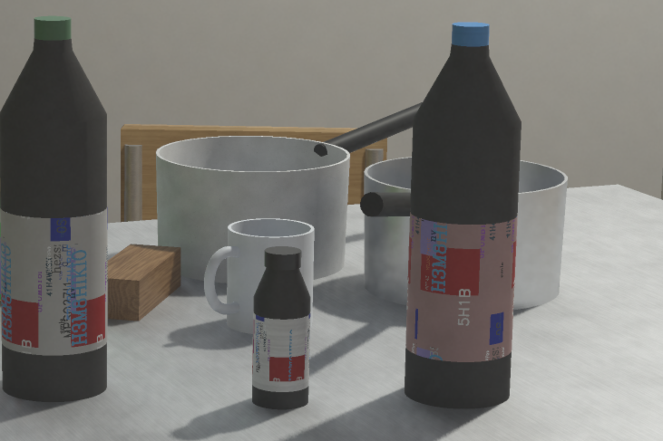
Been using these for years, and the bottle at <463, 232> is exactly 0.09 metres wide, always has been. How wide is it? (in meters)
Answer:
0.09 metres
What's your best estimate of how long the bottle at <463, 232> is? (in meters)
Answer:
Approximately 0.33 metres
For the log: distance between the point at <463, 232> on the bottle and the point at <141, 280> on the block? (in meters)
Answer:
Approximately 0.41 metres
